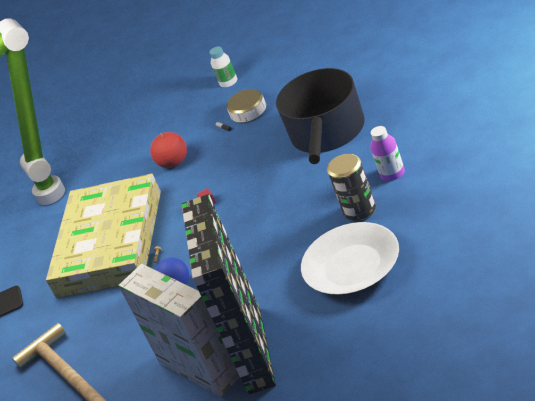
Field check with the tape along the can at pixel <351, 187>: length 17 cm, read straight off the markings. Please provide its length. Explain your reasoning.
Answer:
Real span = 17.0 cm (your figure)
There's nothing to calculate: the length is 17.0 cm.
